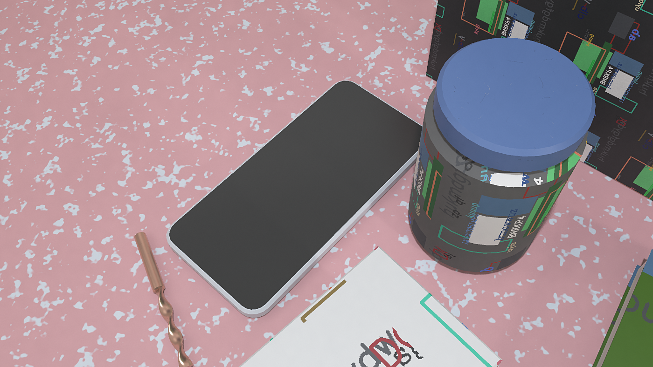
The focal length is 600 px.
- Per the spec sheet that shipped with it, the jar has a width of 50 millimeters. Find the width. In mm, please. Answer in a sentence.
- Width-wise, the jar comes in at 50 millimeters.
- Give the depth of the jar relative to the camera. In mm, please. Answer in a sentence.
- The distance from the camera to the jar is 178 millimeters.
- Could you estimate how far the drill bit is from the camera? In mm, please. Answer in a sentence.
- The distance between the lens and the drill bit is 239 millimeters.
